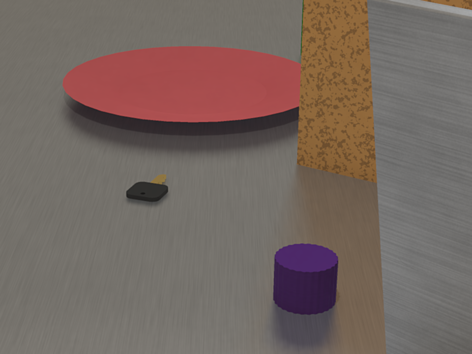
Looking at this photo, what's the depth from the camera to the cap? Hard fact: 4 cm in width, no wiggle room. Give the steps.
Physical span ≈ 4.0 cm (from the question)
Edges: (274, 277), (337, 280)
Apparent span = √((337 − 274)² + (280 − 277)²) = 63 px
Focal length ≈ 1020 px
Distance = focal length × physical span ÷ apparent span = 1020 × 4.0 ÷ 63 = 64.8 cm
